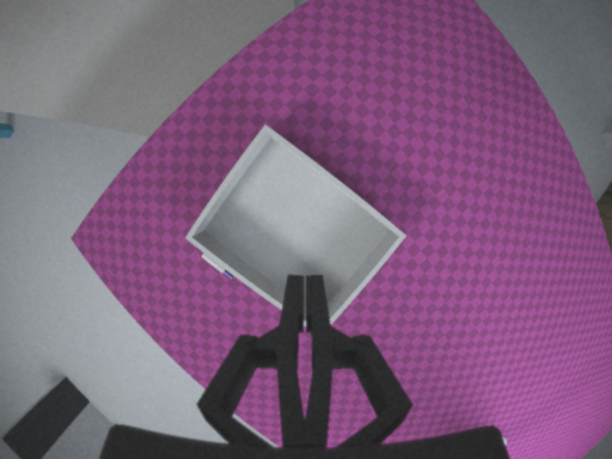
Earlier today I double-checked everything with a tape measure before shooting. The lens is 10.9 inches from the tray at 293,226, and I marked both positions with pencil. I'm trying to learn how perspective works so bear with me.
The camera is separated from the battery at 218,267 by 10.9 inches.
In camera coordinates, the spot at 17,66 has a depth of 9.4 inches.
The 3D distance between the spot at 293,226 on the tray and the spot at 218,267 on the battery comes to 3.1 inches.
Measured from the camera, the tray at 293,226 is 10.9 inches away.
